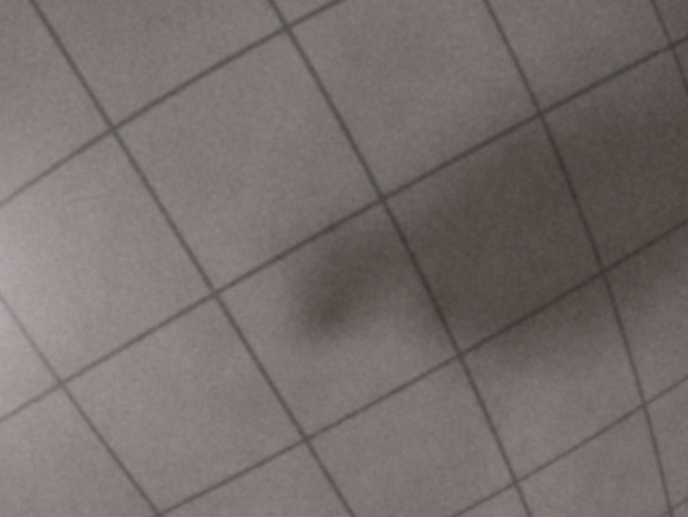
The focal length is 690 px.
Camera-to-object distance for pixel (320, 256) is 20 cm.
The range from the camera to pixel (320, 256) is 20 cm.
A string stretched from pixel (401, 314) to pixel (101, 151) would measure 10 cm.
